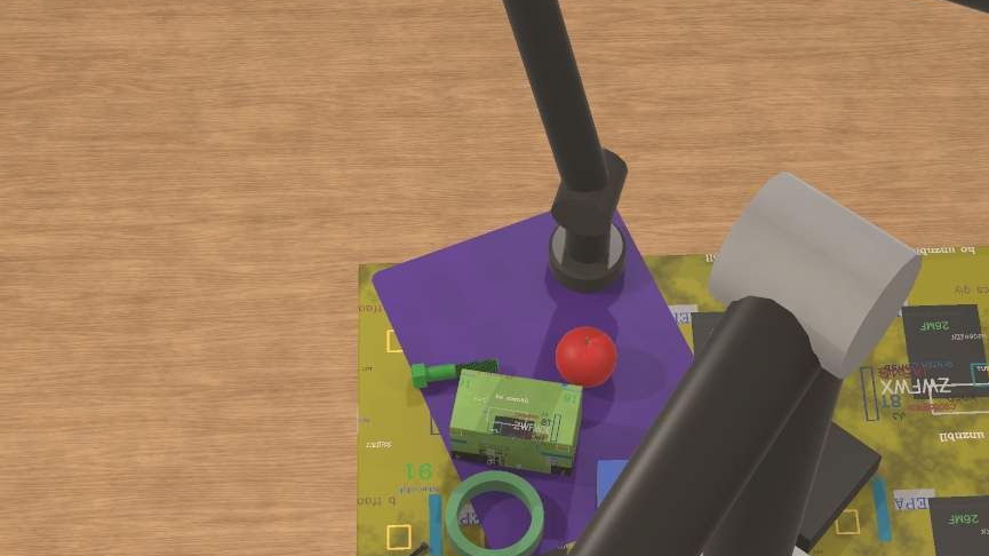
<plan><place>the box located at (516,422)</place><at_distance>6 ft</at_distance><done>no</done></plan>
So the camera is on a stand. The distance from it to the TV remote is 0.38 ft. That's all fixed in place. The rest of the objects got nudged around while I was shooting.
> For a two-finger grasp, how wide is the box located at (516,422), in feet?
0.4
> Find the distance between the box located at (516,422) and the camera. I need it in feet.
6.8
